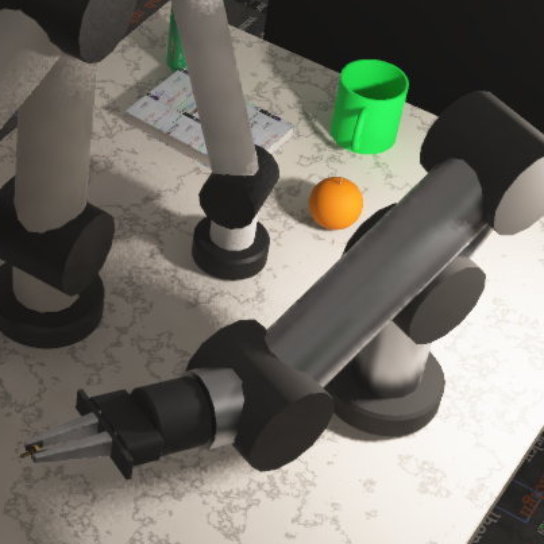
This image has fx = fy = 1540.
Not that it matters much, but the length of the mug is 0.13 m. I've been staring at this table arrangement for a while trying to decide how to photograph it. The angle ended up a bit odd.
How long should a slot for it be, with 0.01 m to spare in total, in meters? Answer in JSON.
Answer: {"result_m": 0.14}
